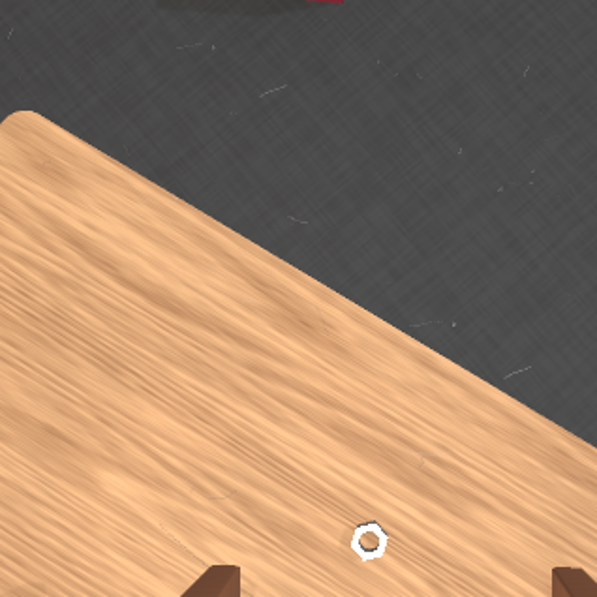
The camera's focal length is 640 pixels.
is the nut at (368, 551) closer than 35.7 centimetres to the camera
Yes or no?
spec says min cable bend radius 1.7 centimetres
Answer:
Yes.
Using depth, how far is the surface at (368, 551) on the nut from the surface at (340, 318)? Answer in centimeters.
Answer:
9.5
